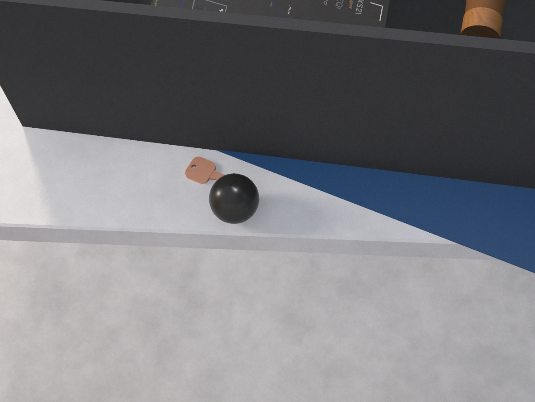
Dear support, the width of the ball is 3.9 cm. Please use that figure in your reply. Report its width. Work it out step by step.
Physical size ~ 3.9 cm, as given
So the width is 3.9 cm.
